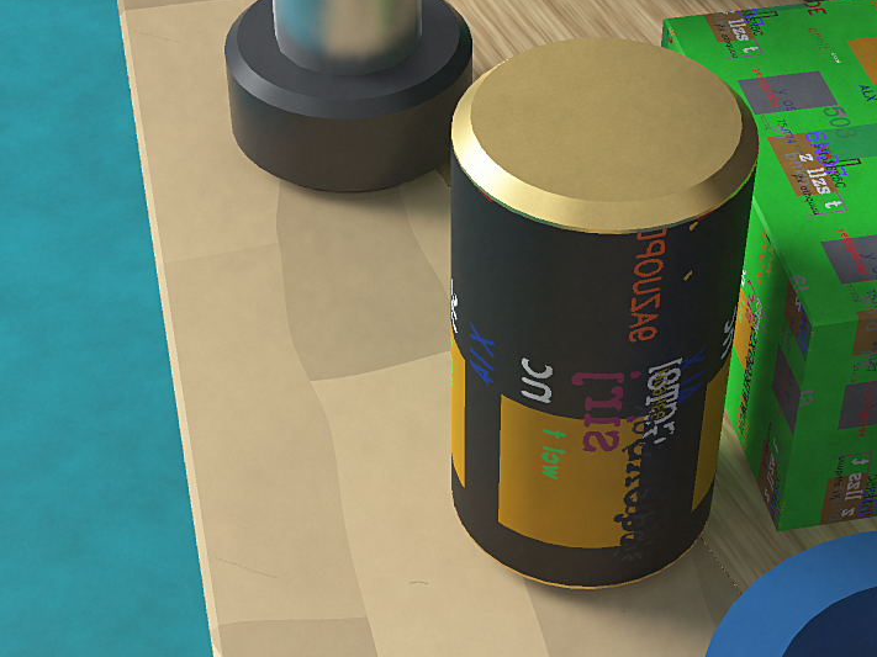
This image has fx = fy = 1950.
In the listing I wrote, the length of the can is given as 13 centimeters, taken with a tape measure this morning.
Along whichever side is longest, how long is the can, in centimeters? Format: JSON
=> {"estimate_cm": 13}
